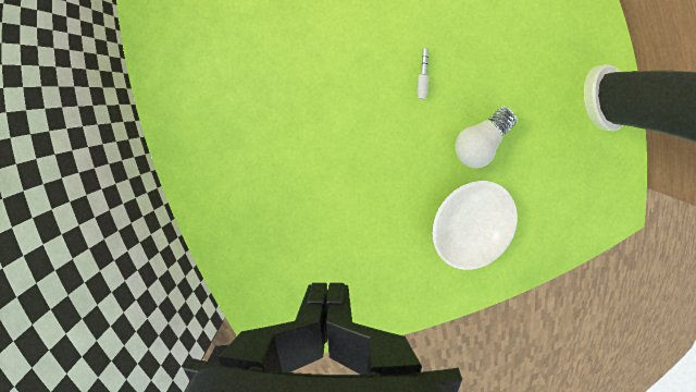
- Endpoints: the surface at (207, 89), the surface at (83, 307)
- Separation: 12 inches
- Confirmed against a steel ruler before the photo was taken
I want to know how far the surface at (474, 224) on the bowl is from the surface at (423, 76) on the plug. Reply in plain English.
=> The segment joining the surface at (474, 224) on the bowl and the surface at (423, 76) on the plug has a length of 6.7 inches.
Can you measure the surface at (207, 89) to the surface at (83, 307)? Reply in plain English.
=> The 3D distance between the surface at (207, 89) and the surface at (83, 307) comes to 12 inches.
